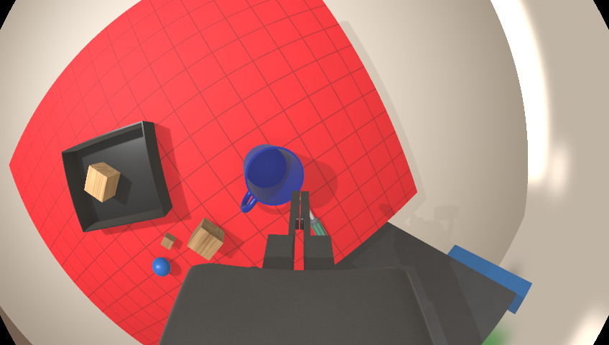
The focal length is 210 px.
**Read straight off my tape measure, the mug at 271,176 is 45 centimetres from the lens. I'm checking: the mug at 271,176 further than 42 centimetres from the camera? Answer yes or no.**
yes

